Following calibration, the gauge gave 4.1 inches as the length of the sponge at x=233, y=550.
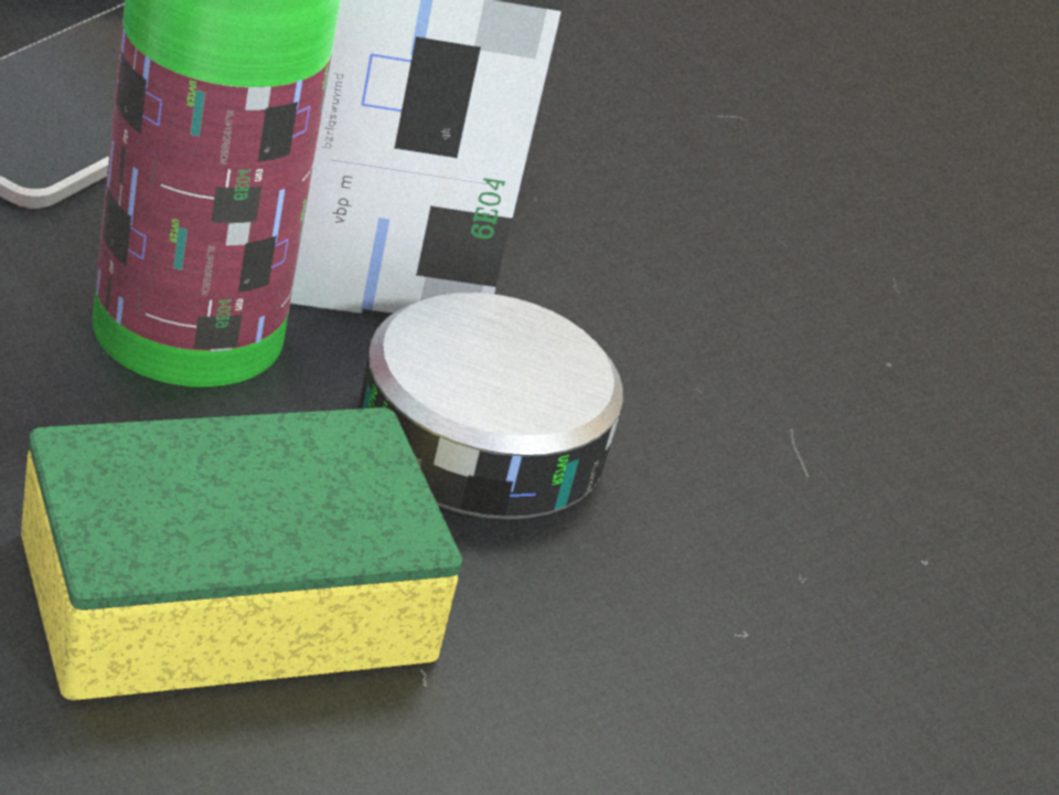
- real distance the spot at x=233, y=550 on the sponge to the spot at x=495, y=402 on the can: 4.1 inches
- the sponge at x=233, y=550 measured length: 4.1 inches
